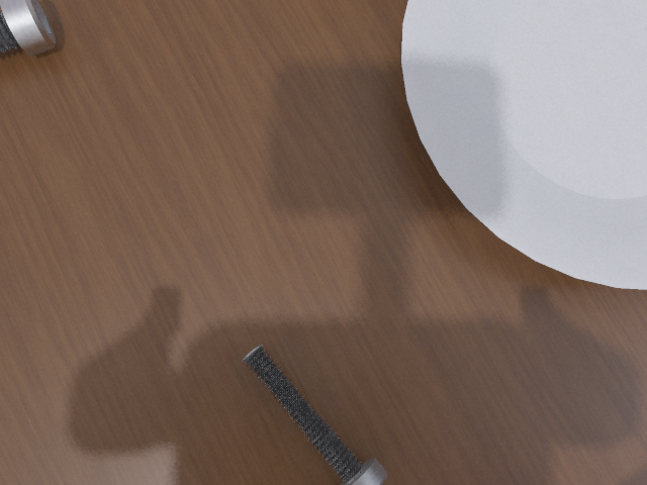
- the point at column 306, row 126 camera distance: 21 cm
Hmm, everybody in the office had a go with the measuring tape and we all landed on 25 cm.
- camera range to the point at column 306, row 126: 25 cm
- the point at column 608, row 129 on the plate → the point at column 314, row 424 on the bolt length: 16 cm
